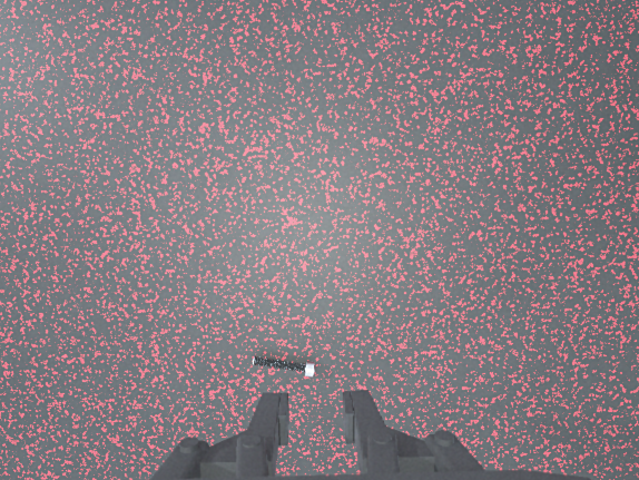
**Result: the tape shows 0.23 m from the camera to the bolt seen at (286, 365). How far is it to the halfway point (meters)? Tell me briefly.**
Going by the figure you gave, it's 0.115 m.

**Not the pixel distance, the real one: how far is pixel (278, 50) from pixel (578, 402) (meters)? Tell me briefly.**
As the crow flies, pixel (278, 50) to pixel (578, 402) is 0.234 m.

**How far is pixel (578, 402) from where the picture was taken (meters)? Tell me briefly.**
The camera is separated from pixel (578, 402) by 0.238 m.

